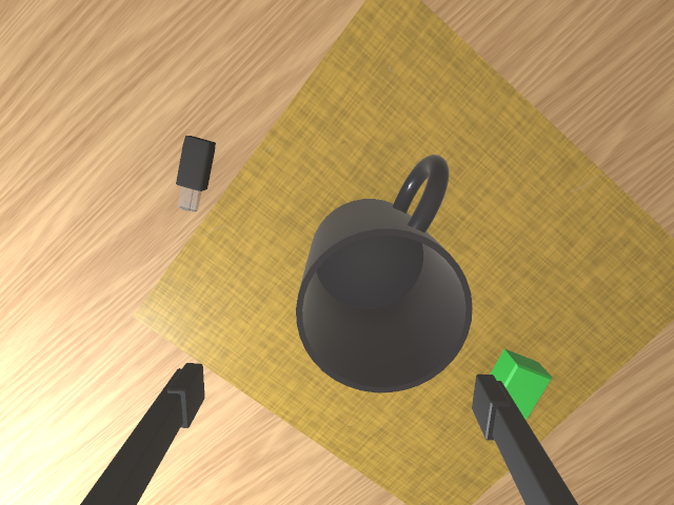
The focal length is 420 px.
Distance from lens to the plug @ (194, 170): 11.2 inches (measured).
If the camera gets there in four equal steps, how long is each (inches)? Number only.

2.8

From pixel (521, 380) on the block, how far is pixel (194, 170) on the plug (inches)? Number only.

11

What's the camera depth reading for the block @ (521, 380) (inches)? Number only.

12.2

